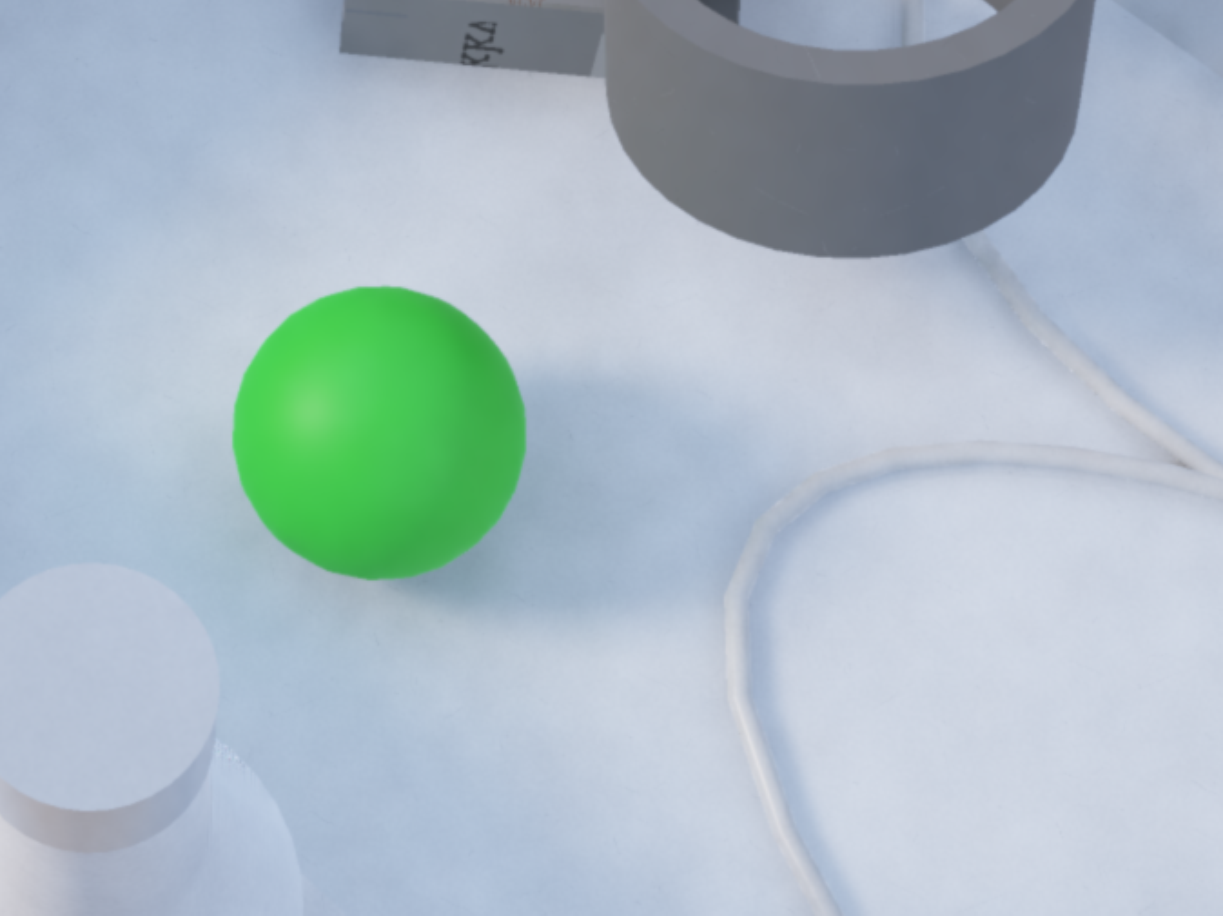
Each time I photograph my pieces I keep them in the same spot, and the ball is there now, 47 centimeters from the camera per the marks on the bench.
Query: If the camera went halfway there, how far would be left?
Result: 23.5 centimeters.
